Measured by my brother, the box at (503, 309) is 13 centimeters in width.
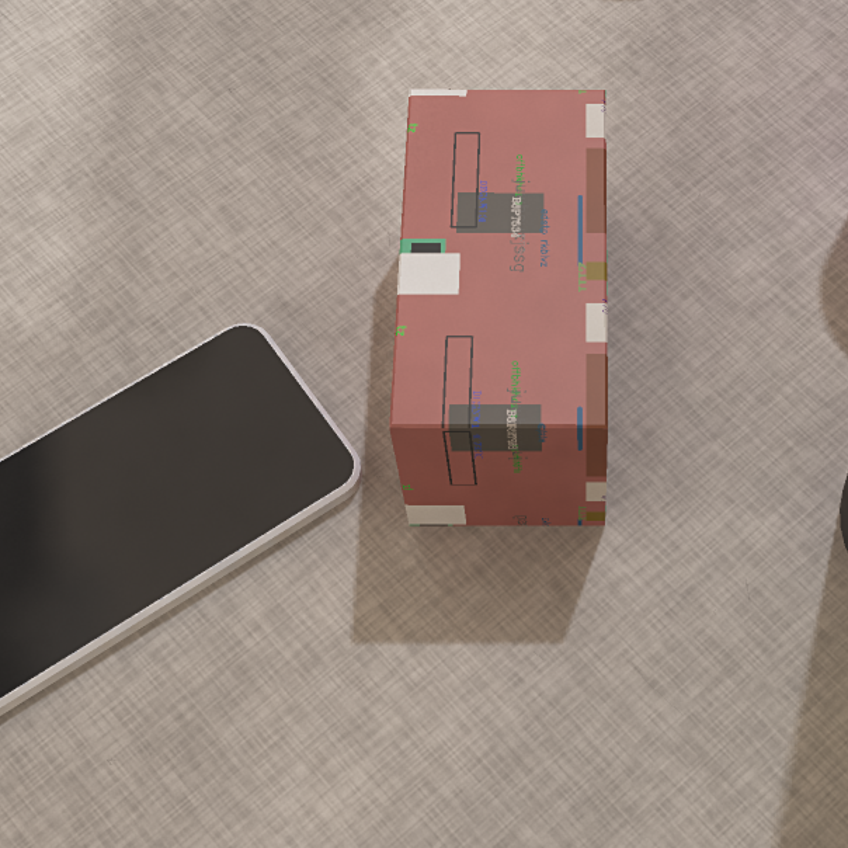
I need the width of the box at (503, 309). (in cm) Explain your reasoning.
Physical span ≈ 13.0 cm (given)
So the width is 13.0 cm.
